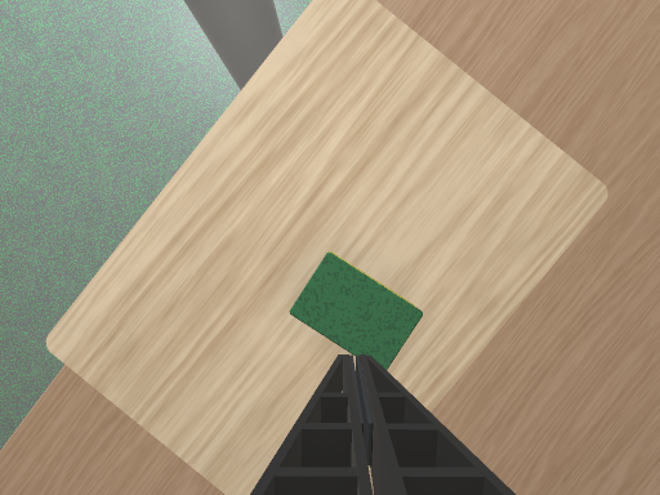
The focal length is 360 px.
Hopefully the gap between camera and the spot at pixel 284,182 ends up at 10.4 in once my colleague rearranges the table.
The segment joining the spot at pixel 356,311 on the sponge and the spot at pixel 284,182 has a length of 5.3 in.
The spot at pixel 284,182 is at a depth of 12.9 in.
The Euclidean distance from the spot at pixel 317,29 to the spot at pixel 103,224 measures 42 in.
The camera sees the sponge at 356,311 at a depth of 11.4 in.
